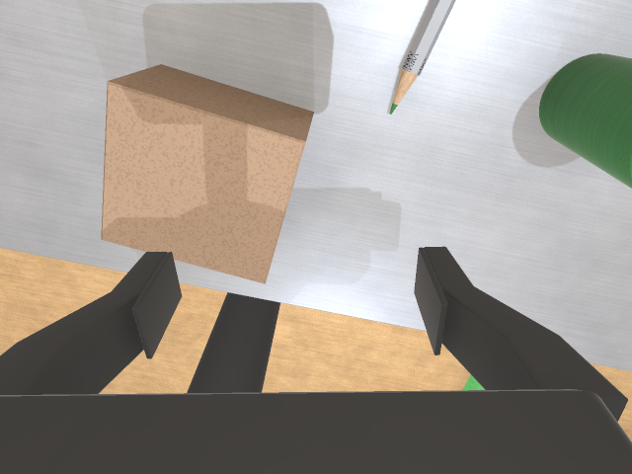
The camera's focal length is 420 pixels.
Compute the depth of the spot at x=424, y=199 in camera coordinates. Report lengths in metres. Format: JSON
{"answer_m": 0.213}
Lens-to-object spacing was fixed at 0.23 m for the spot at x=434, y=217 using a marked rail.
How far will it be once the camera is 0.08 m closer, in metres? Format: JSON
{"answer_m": 0.15}
